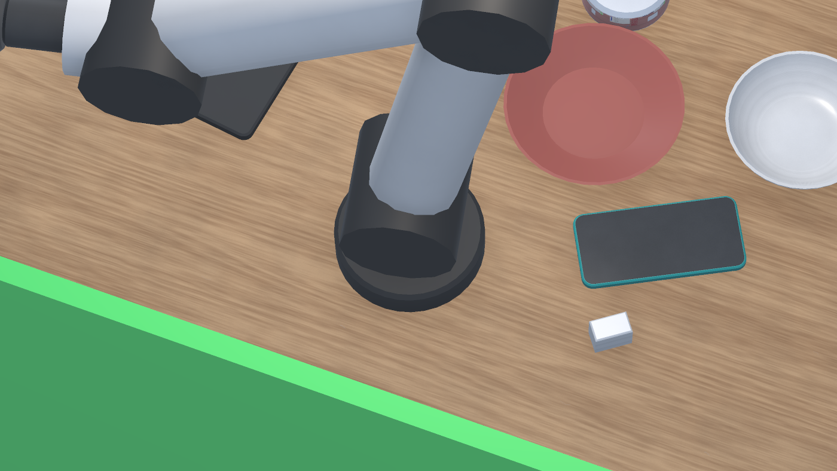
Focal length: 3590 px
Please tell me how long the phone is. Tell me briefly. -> It measures roughly 0.15 metres.
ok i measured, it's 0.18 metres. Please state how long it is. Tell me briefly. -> 0.18 metres.
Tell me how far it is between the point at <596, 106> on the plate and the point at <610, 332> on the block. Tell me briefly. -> 0.28 metres
